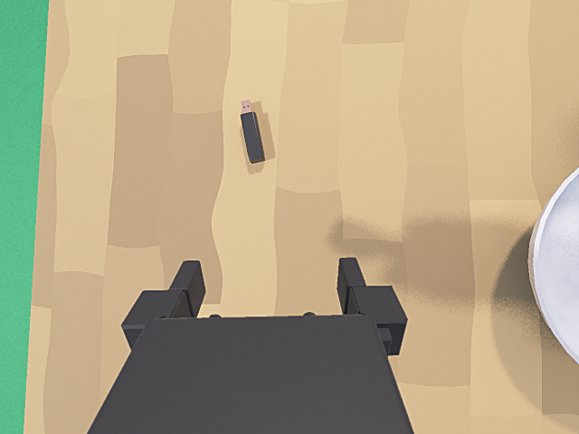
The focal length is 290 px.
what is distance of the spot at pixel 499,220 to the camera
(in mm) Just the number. 238
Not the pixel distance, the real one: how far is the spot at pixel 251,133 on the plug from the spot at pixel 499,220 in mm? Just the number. 219
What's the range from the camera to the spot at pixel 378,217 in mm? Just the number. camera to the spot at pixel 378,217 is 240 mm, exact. 240
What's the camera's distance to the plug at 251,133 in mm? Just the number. 239
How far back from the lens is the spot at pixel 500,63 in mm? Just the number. 237
